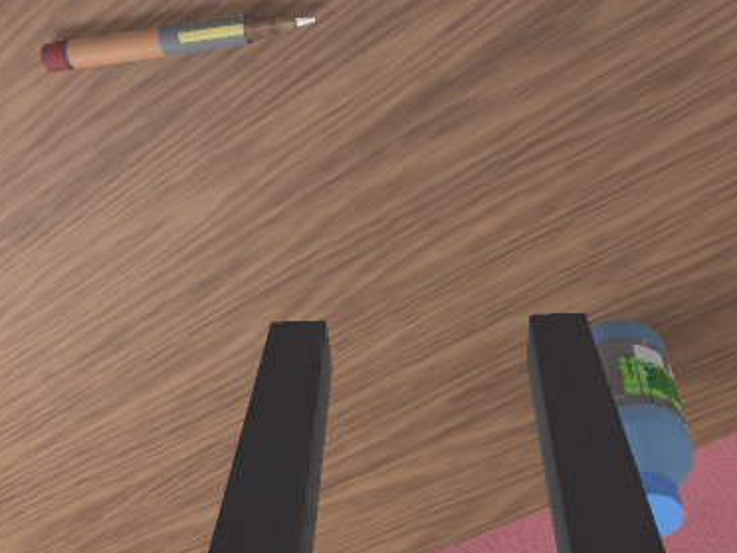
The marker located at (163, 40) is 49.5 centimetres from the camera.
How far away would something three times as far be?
148.5 centimetres
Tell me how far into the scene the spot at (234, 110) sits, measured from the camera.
about 53.3 centimetres
